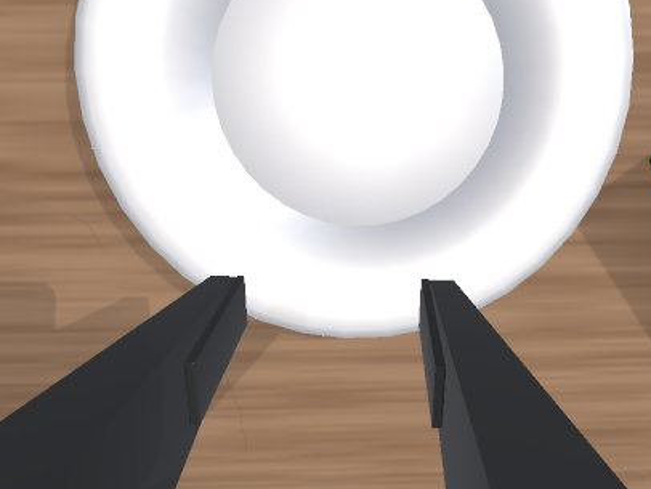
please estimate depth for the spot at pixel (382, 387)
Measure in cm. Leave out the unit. 20.9
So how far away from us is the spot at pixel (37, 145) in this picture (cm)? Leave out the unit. 18.8
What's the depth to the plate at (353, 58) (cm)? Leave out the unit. 16.4
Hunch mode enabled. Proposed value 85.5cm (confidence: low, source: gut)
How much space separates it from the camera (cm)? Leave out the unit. 16.4
